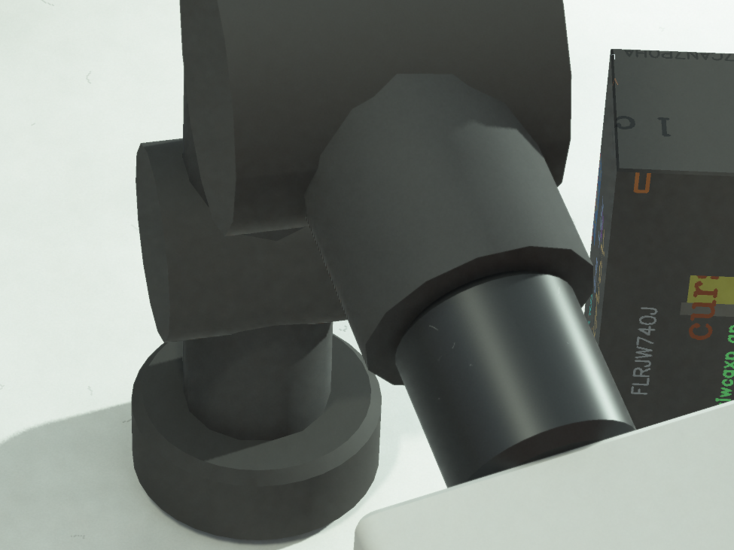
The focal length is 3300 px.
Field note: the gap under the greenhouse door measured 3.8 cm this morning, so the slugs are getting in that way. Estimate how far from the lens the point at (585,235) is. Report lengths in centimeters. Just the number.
132.2
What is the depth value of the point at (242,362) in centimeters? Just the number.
115.2
